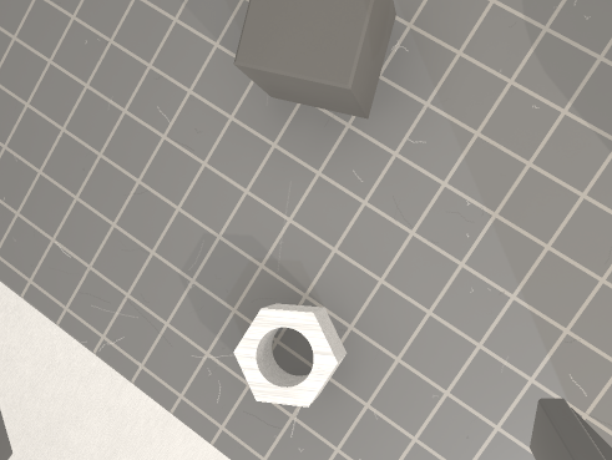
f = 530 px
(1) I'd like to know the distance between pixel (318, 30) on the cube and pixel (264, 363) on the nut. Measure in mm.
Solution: It's about 134 millimetres.
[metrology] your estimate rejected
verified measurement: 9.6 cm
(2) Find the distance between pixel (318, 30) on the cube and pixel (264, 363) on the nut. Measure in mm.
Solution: I'll go with the given 96 millimetres.
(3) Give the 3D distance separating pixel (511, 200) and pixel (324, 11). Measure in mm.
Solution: I get 74 millimetres.
